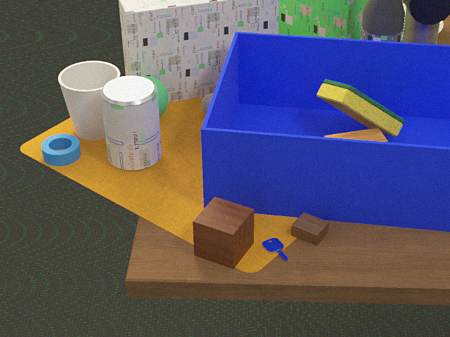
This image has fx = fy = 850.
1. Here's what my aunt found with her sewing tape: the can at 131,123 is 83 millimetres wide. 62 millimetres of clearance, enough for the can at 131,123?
No
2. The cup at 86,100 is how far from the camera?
Depth: 1337 millimetres.
